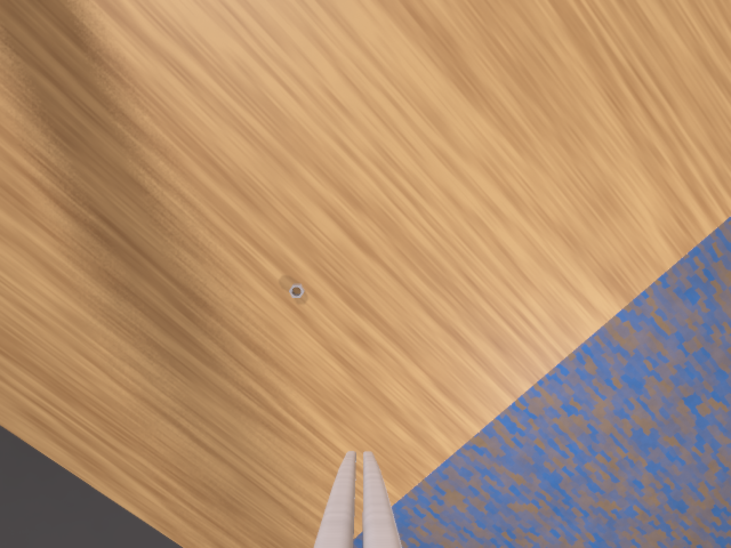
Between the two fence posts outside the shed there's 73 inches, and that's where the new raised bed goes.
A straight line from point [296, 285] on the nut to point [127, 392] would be 6.2 inches long.
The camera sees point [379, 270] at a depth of 10.2 inches.
